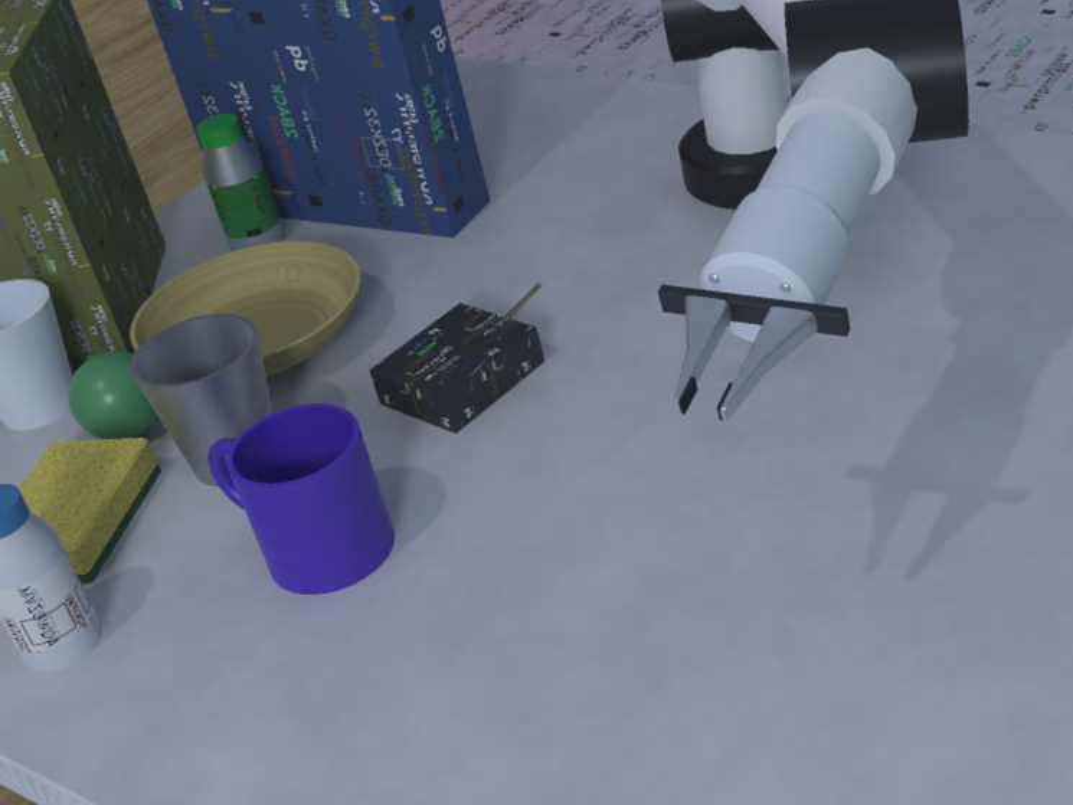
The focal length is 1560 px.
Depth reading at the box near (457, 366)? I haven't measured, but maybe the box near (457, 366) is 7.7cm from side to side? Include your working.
Physical span ≈ 9.4 cm
Endpoints: (399, 411), (519, 321)
Span in pixels = √((519 - 399)² + (411 - 321)²) = 150 px
Distance from the camera = focal length · physical span / span in pixels = 1560 · 9.4 / 150 = 97.8 cm
